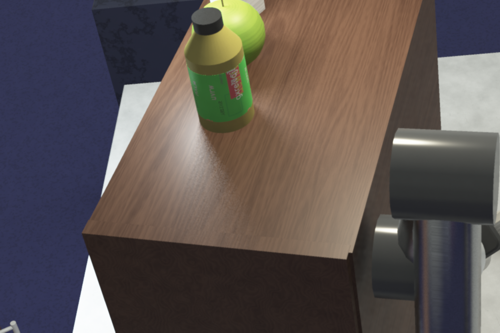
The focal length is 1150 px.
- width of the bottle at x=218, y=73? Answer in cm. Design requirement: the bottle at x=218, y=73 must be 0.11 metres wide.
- Approximately 5.7 centimetres.
